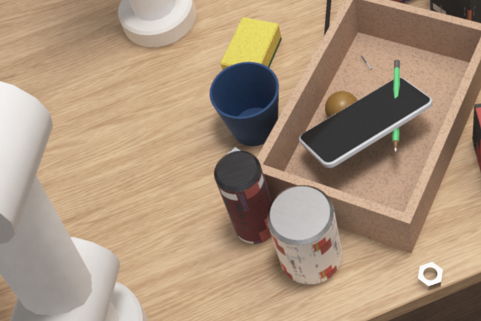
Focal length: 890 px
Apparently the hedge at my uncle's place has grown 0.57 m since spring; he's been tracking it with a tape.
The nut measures 0.03 m across.
